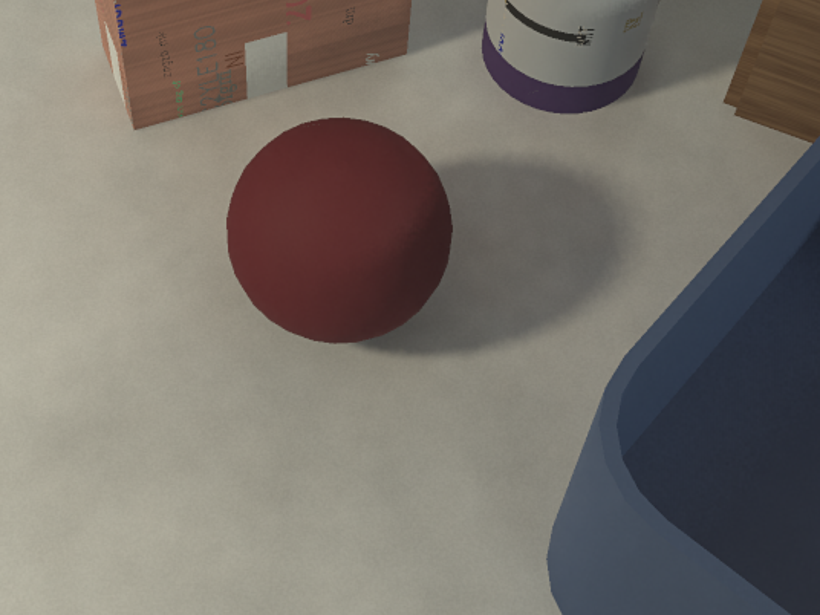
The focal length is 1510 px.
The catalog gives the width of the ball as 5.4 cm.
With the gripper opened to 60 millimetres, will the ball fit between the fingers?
yes
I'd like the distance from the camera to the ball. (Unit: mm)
346 millimetres
